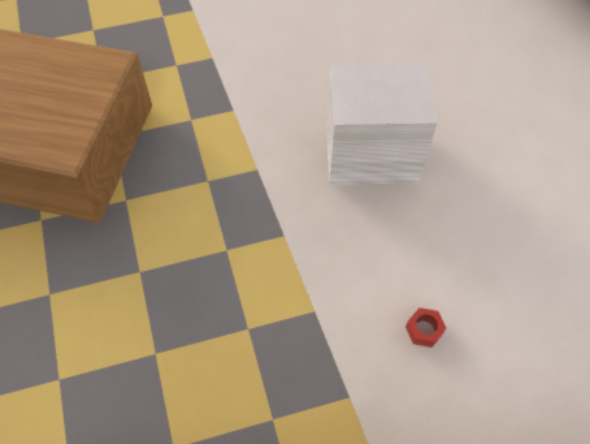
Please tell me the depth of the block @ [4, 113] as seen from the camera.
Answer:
roughly 19.2 cm
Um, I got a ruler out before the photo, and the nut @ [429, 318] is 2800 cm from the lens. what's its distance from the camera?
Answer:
It looks closer to 18.3 cm, so I'd double-check that 2800 cm.
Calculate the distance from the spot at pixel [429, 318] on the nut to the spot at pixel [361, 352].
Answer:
roughly 2.2 cm
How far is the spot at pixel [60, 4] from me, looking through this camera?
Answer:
roughly 25.7 cm
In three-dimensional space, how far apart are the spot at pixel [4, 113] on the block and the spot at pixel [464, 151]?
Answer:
roughly 14.9 cm
